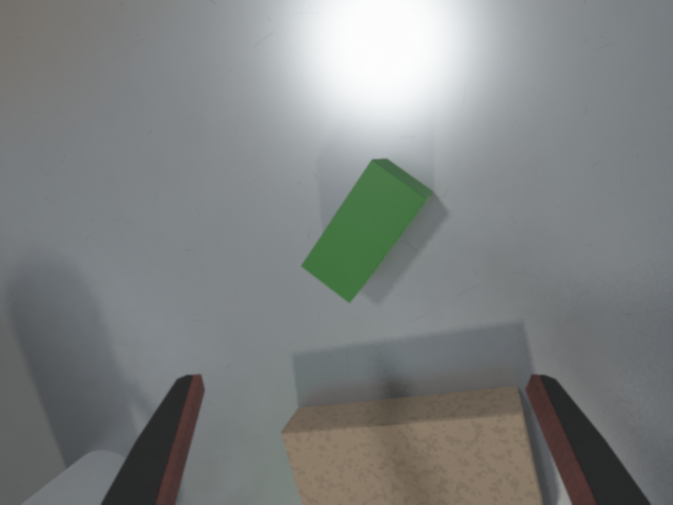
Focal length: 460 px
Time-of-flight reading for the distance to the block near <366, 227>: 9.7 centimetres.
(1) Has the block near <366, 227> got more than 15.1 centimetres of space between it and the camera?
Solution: no
